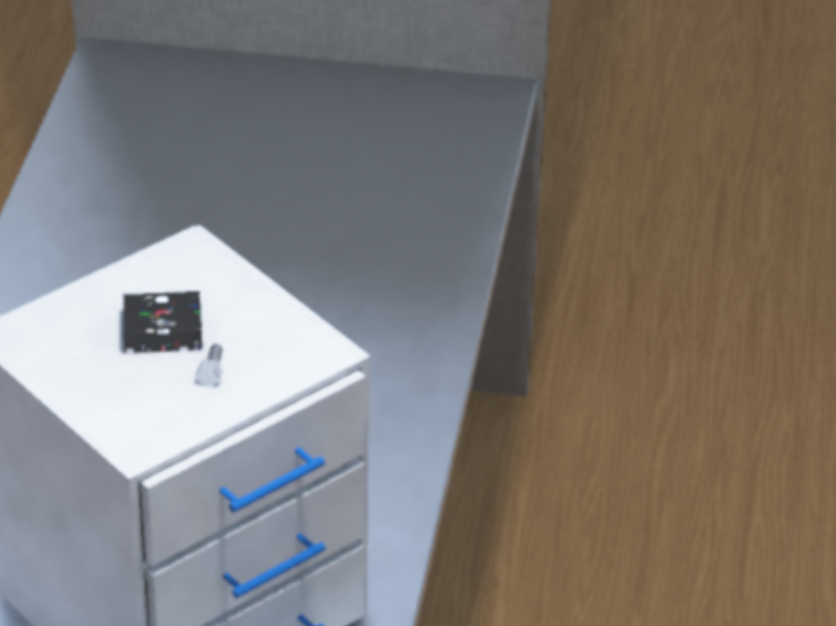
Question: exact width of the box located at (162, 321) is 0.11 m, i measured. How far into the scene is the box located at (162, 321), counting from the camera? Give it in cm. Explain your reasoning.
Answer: Real size = 11.0 cm (as stated)
Edges: (122, 323), (201, 320)
Apparent size = sqrt((201 - 122)**2 + (323 - 320)**2) = 79 px
Focal length ~ 2760 px
Depth = focal length * real size / apparent size = 2760 * 11.0 / 79 = 384.3 cm
